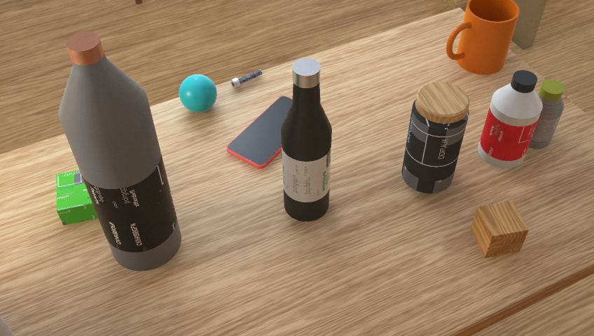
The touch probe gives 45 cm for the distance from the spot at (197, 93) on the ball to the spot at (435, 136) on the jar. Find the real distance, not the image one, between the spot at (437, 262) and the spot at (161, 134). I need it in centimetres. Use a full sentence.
The straight-line distance between the spot at (437, 262) and the spot at (161, 134) is 55.1 cm.
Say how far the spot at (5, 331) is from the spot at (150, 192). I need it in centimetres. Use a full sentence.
The Euclidean distance from the spot at (5, 331) to the spot at (150, 192) measures 25.2 cm.
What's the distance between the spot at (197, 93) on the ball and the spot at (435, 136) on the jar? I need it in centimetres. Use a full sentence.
The distance from the spot at (197, 93) on the ball to the spot at (435, 136) on the jar is 45 cm.
